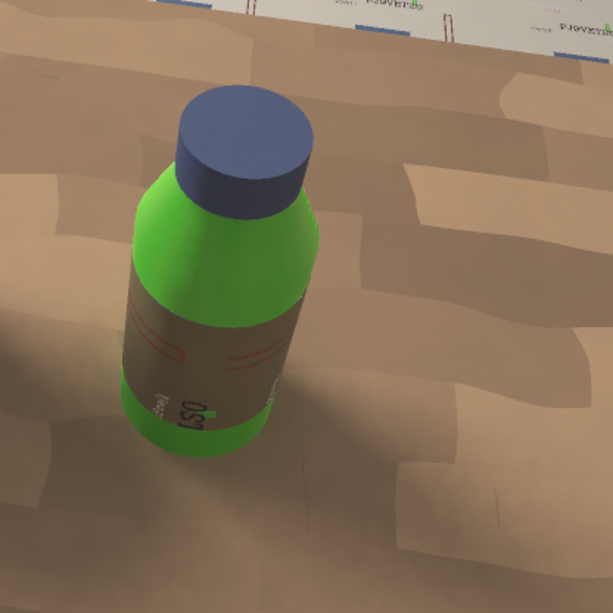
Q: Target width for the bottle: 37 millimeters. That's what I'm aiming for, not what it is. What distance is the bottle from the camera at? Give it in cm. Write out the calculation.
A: Real size ≈ 4.4 cm
Opposite edges: (133, 246), (304, 295)
Apparent size = √((304 - 133)² + (295 - 246)²) = 178 px
Focal length ≈ 1090 px
Depth = focal length × real size / apparent size = 1090 × 4.4 / 178 = 26.9 cm
